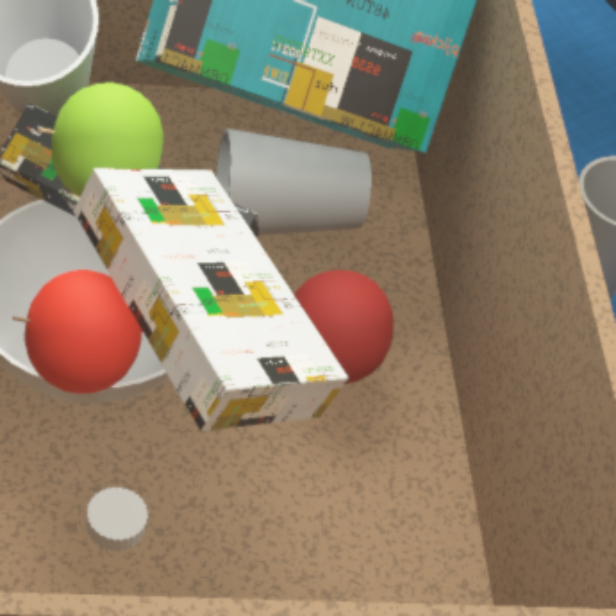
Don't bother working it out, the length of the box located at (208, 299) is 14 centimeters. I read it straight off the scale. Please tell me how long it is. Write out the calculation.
Real span = 14.0 cm (from the question)
So the length is 14.0 cm.
